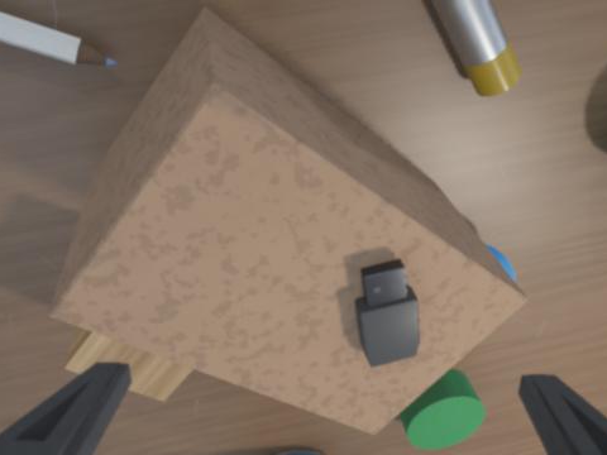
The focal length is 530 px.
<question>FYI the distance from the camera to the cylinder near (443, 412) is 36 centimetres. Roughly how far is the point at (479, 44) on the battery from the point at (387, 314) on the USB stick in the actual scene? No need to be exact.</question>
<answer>13 centimetres</answer>
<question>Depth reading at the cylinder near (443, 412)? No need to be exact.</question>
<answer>36 centimetres</answer>
